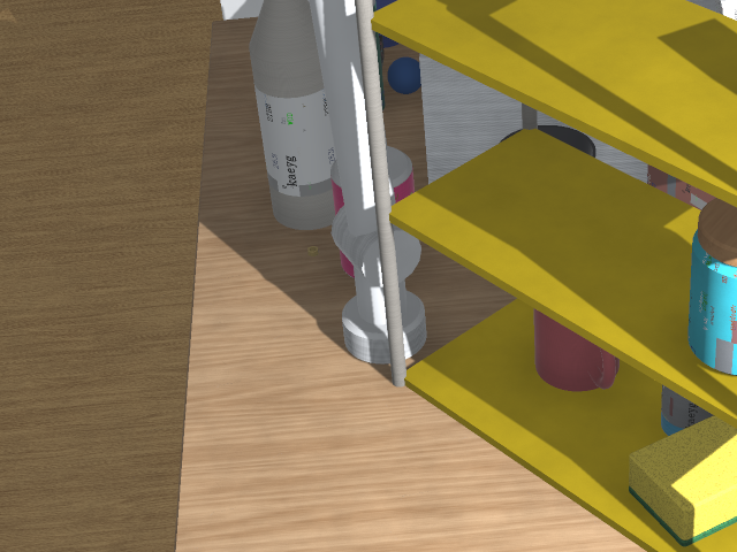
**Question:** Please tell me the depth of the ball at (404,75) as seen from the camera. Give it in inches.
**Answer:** 68.2 inches

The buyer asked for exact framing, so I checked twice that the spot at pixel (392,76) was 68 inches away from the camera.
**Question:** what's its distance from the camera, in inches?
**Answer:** 68 inches

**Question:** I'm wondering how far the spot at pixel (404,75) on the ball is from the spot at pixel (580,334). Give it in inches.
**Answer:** 25.1 inches

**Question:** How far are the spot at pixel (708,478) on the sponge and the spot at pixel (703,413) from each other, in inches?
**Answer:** 3.2 inches

